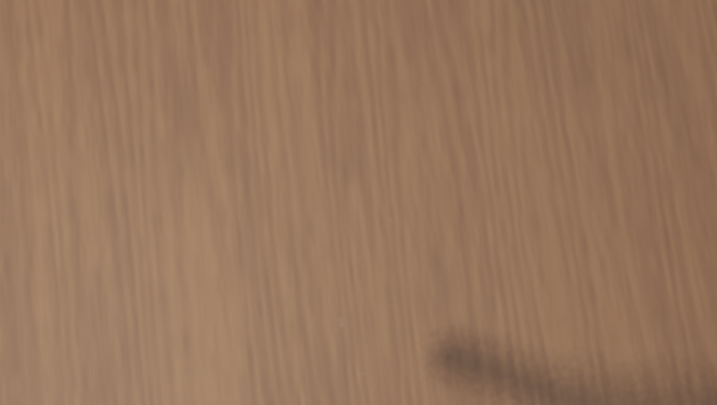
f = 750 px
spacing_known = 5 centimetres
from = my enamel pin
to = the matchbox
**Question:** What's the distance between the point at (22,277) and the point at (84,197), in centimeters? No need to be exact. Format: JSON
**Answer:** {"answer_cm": 4}

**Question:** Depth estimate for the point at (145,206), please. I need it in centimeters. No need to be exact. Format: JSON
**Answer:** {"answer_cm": 30}

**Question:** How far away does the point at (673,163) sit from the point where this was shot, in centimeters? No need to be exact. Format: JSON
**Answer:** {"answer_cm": 30}

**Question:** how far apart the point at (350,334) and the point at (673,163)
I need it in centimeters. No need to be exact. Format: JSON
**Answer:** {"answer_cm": 14}

